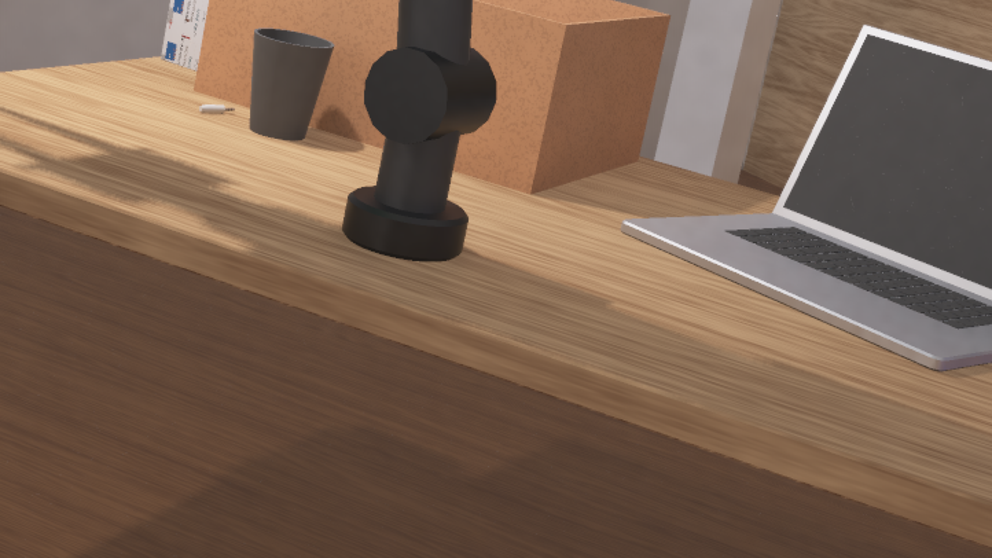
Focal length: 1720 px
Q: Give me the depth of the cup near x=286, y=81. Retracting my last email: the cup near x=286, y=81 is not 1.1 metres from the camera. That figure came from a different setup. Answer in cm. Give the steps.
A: Physical size ≈ 6.5 cm
Edge pixels: (251, 81), (318, 88)
Size in the image = √((318 - 251)² + (88 - 81)²) = 67 px
Distance = focal length × physical size / size in the image = 1720 × 6.5 / 67 = 166.9 cm
